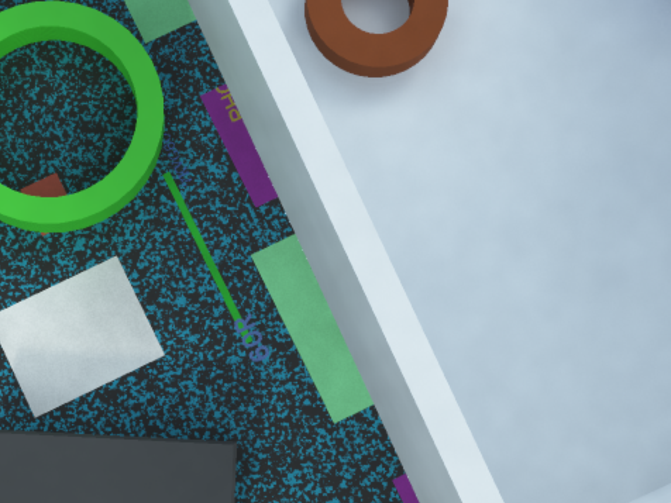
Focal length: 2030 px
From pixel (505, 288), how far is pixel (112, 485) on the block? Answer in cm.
approx 19.1 centimeters

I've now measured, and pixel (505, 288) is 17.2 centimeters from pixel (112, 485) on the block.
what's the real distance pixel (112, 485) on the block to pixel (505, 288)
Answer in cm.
I get 17.2 centimeters.

